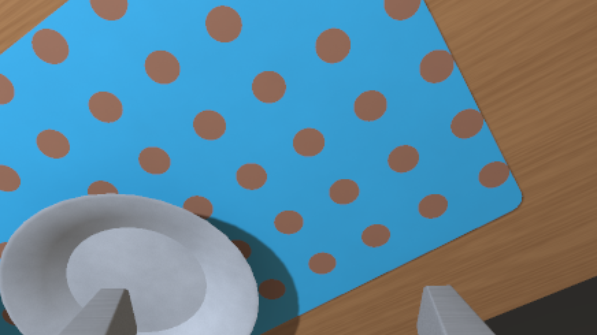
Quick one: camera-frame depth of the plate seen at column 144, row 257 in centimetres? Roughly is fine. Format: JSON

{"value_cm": 35}

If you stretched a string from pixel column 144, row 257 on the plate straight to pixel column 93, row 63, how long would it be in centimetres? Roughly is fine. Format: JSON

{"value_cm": 13}

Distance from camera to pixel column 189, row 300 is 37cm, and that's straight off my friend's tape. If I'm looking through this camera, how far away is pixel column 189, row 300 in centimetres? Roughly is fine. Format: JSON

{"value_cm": 37}

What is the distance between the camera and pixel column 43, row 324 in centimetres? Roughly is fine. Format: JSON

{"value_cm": 36}

